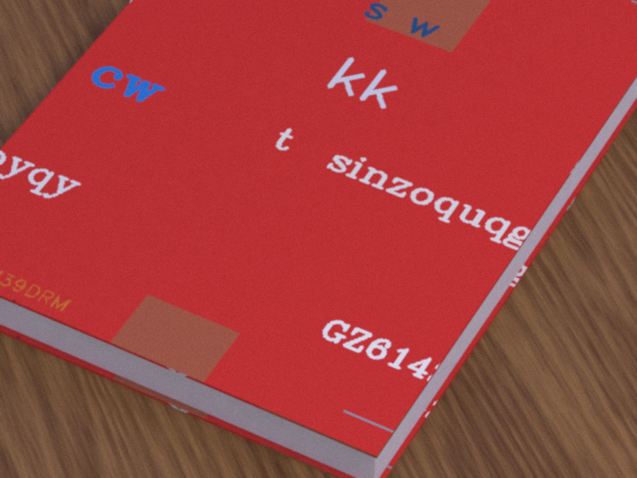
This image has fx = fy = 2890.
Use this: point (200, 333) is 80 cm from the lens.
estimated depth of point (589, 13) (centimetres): 89
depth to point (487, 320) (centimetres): 82
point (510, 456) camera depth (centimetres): 79
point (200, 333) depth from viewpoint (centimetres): 80
